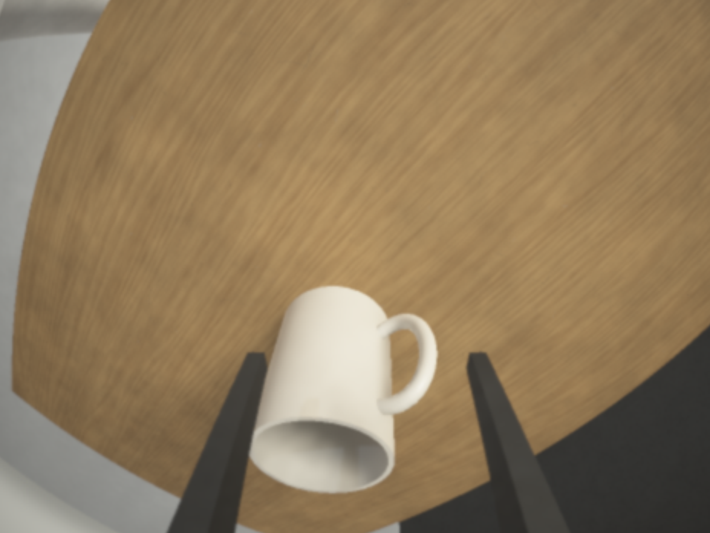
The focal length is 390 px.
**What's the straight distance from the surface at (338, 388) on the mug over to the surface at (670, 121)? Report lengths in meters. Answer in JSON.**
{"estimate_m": 0.281}

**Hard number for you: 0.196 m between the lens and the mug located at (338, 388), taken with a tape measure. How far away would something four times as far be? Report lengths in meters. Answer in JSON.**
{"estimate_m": 0.784}

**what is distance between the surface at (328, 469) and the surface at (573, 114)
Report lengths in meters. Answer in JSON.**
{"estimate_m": 0.276}

